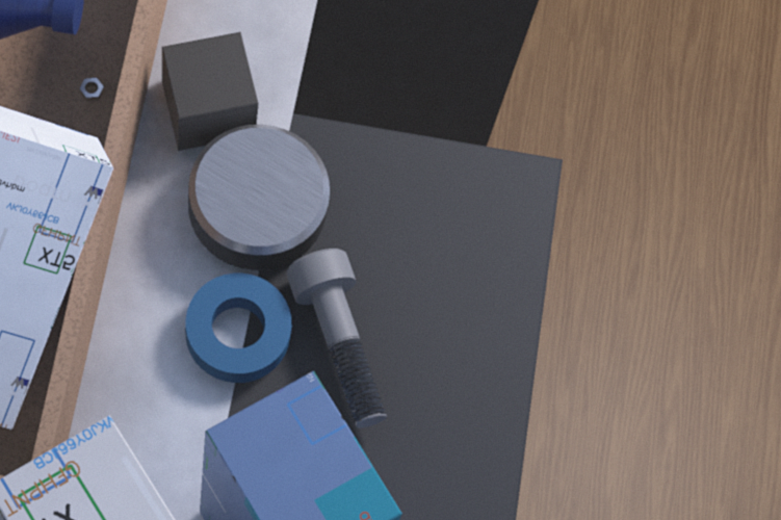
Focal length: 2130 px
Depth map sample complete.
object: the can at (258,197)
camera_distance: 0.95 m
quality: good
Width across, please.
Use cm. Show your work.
Depth = 95.0 cm (given)
Edges: (188, 197), (329, 197)
Span in the image = 329 - 188 = 141 px
True span = depth · span in the image / focal length = 95.0 · 141 / 2130 = 6.3 cm
